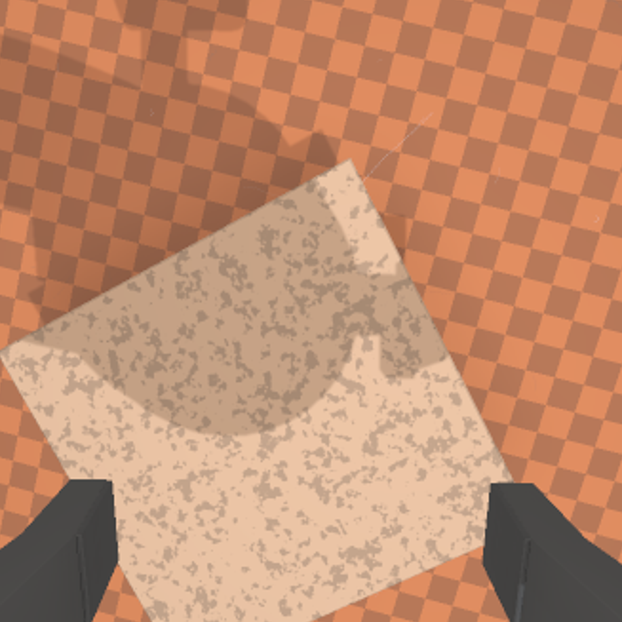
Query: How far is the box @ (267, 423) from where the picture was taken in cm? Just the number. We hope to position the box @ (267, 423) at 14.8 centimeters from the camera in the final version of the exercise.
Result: 21.1
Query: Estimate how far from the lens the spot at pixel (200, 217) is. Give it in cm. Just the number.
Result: 26.4
